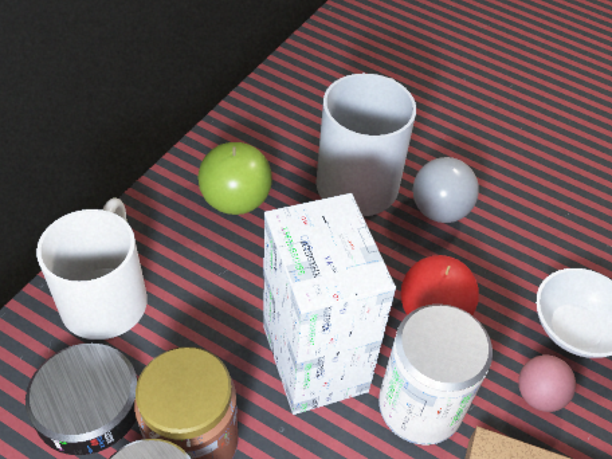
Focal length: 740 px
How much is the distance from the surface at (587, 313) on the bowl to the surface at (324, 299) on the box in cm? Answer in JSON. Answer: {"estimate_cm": 32.6}
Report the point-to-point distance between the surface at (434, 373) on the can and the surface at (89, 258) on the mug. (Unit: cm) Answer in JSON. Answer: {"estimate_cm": 33.7}
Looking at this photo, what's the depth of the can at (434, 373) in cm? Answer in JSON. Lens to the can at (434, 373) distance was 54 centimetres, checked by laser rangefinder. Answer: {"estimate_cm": 54}
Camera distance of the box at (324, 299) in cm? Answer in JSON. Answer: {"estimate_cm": 50.7}
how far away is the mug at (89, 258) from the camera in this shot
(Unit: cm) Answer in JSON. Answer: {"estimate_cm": 69.3}
